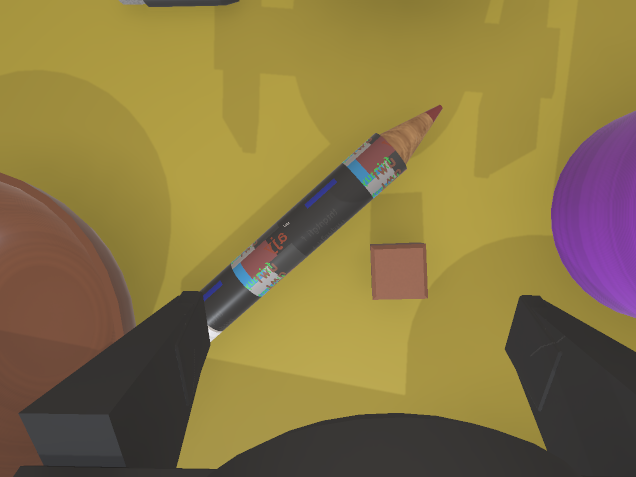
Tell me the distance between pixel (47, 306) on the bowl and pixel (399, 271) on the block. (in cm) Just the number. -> 16
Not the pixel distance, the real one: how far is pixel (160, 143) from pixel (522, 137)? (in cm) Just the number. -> 15
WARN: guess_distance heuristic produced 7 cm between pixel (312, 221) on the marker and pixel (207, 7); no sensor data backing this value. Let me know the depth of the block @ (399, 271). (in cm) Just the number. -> 15
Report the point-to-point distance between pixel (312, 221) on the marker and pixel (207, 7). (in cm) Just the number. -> 11
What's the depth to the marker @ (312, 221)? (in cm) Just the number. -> 16
